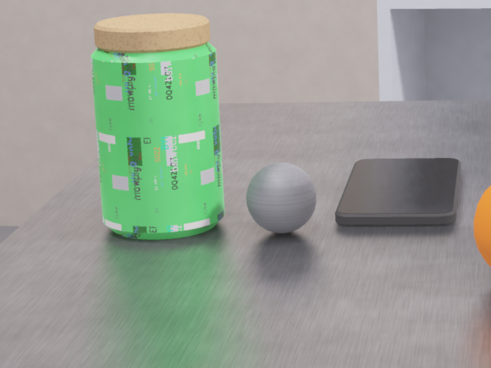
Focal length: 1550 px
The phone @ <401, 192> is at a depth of 102.7 cm.
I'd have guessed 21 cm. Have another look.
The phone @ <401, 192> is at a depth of 102.7 cm.
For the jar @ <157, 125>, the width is 7.6 cm.
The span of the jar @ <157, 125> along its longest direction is 14.2 cm.
